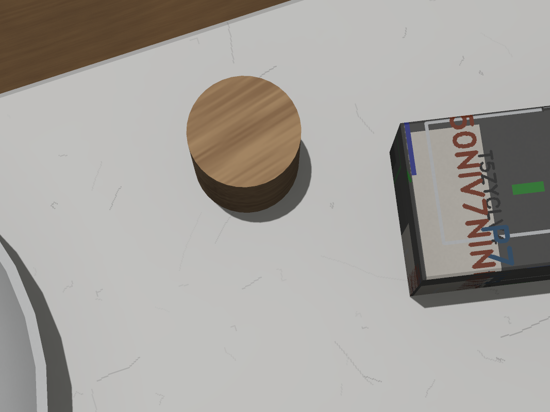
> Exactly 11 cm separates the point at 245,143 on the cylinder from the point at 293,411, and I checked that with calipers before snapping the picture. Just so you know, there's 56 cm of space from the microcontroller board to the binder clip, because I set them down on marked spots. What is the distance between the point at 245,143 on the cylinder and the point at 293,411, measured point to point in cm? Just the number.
11
